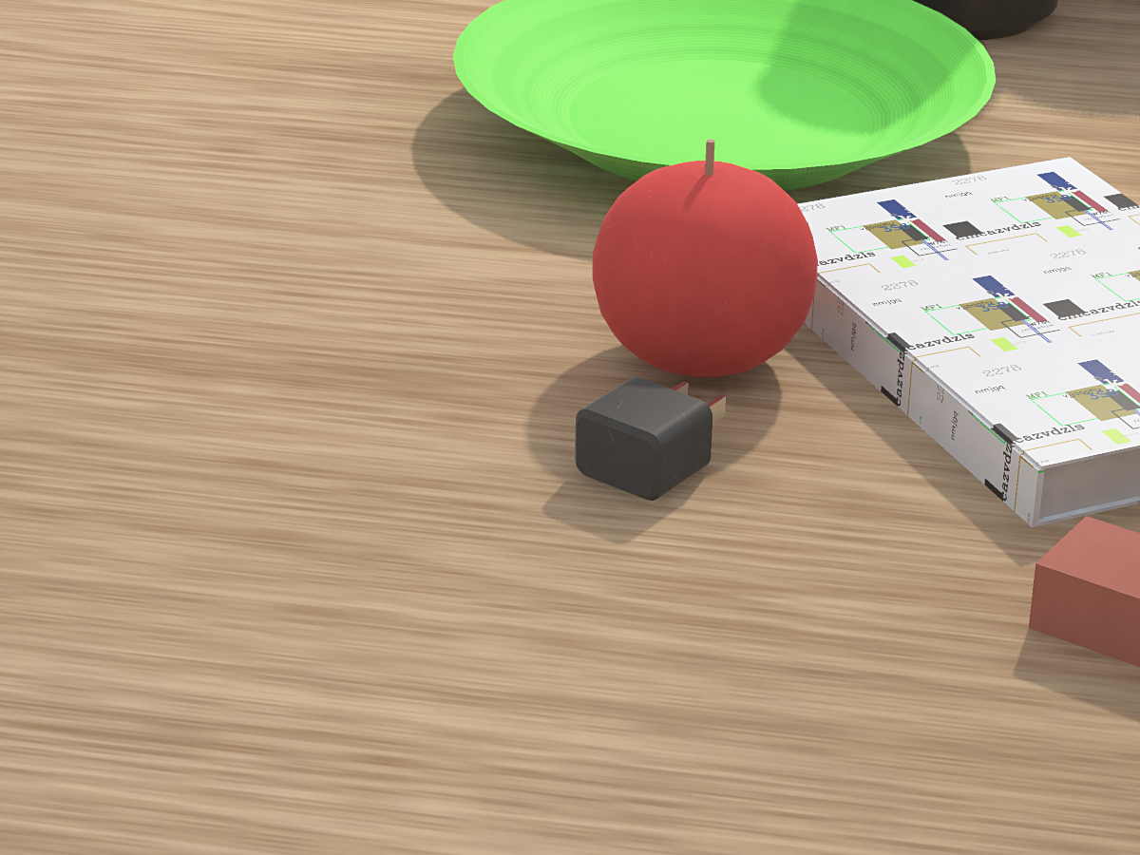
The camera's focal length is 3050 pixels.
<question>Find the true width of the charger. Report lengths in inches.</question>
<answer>Looks like 1.5 inches.</answer>
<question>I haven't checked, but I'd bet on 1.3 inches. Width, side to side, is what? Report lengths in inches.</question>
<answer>Somewhere near 1.5 inches.</answer>
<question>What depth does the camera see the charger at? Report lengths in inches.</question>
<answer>Roughly 32 inches.</answer>
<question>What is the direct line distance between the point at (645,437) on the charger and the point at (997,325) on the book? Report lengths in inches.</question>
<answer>Around 4.9 inches.</answer>
